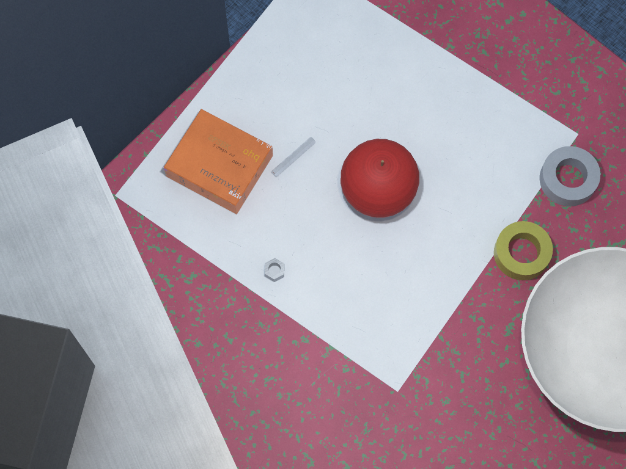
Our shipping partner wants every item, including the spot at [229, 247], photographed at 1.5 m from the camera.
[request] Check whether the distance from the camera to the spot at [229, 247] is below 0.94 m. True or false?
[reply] False.
